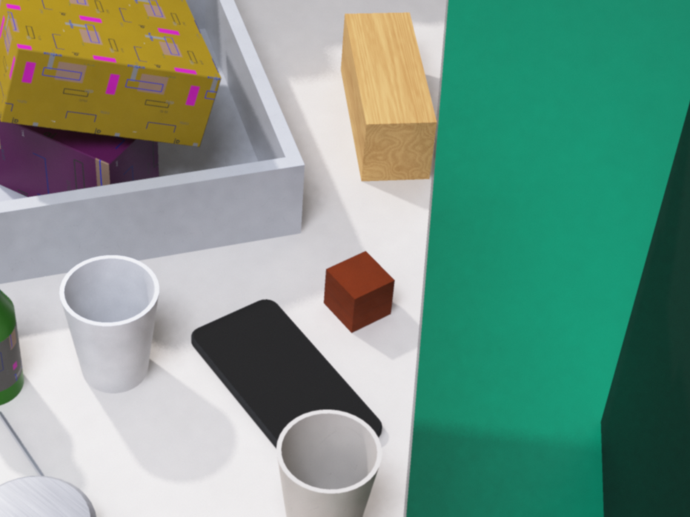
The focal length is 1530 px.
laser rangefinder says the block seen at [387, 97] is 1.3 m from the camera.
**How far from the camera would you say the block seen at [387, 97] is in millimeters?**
1300 mm

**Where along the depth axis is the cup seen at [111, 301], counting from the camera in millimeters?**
1138 mm

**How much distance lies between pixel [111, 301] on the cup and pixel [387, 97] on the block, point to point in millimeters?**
314 mm

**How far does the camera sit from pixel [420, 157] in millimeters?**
1306 mm

